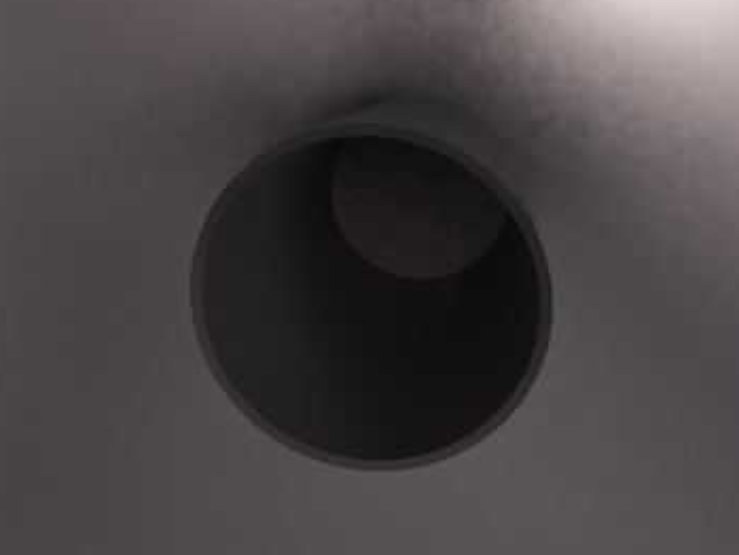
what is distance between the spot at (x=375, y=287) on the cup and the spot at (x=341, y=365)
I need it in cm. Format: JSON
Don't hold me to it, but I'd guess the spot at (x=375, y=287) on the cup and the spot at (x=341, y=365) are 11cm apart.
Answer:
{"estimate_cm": 5.1}
